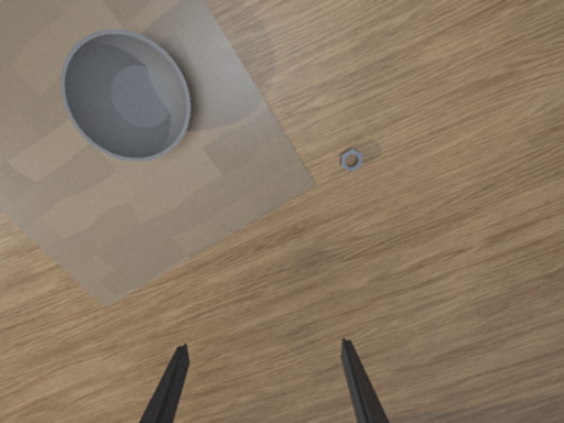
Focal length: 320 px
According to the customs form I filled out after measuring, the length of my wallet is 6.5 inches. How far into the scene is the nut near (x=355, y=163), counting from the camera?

About 12.1 inches from the camera.

